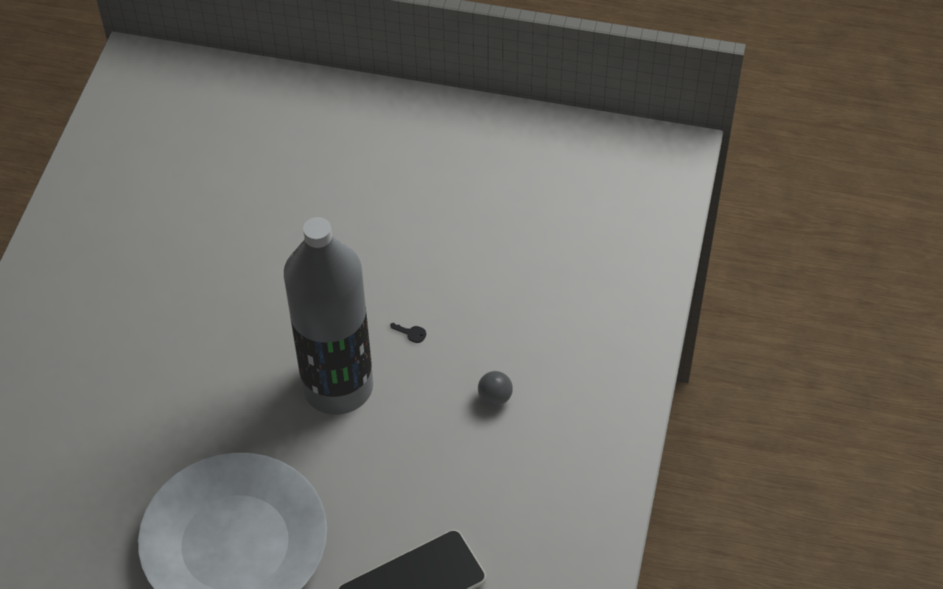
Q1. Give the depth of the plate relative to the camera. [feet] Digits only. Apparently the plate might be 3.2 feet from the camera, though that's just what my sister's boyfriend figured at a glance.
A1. 6.6

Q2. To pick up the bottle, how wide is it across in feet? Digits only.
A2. 0.3

